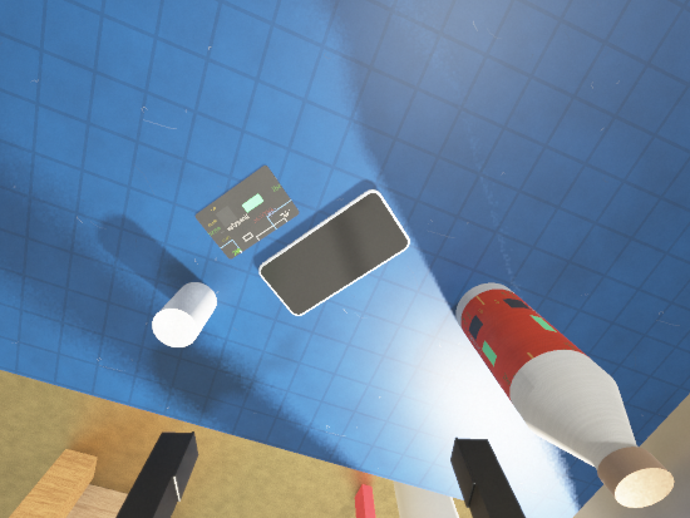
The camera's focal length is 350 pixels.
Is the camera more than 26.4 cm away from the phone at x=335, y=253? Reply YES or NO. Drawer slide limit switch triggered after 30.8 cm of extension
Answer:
YES
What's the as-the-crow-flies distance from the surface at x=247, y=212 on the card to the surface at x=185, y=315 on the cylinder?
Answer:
roughly 10.9 cm
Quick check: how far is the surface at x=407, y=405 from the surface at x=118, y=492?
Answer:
roughly 199.8 cm
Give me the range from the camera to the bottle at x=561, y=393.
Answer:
roughly 22.9 cm
